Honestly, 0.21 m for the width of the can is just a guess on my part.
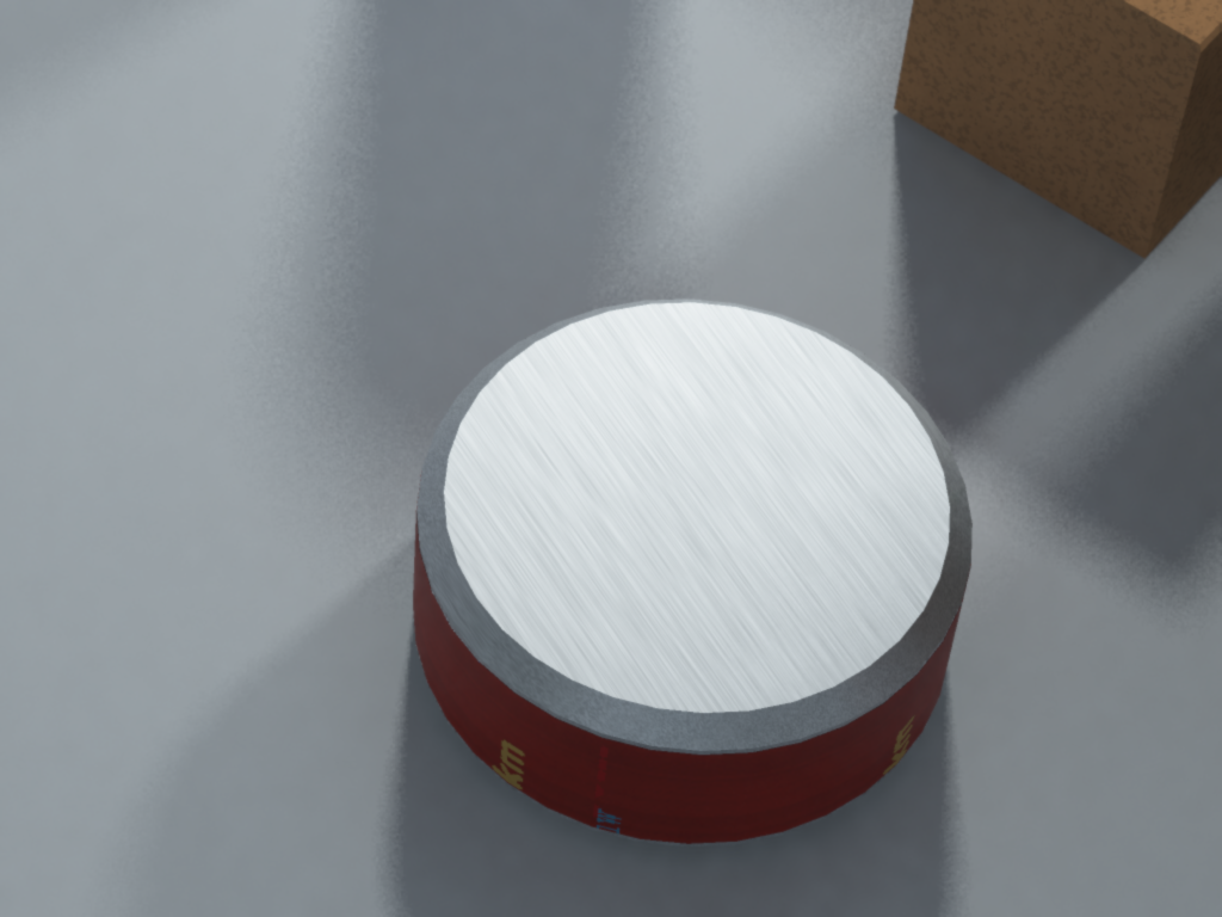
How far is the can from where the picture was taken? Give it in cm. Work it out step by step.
Actual size ≈ 8.3 cm
Opposite edges: (416, 508), (954, 636)
Size in pixels = √((954 − 416)² + (636 − 508)²) = 553 px
Focal length ≈ 3840 px
Depth = focal length × actual size ÷ size in pixels = 3840 × 8.3 ÷ 553 = 57.6 cm
